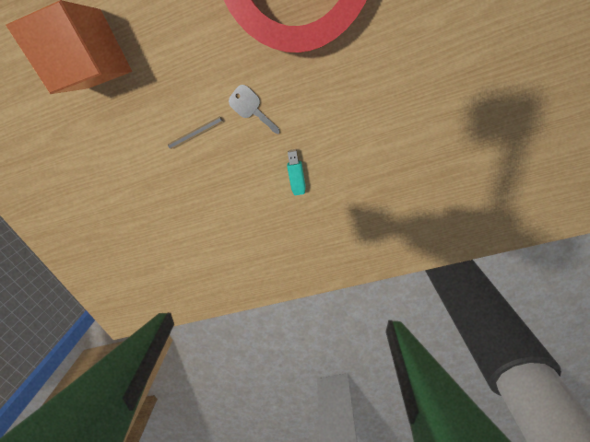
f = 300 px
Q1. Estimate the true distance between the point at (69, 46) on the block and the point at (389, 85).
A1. The distance is about 23.7 centimetres.

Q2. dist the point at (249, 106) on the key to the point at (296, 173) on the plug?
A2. About 7.1 centimetres.

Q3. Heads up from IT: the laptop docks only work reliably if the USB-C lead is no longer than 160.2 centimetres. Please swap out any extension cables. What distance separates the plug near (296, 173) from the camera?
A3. Maybe 27.6 centimetres.

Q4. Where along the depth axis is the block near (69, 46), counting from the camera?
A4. I'd say 20.2 centimetres.

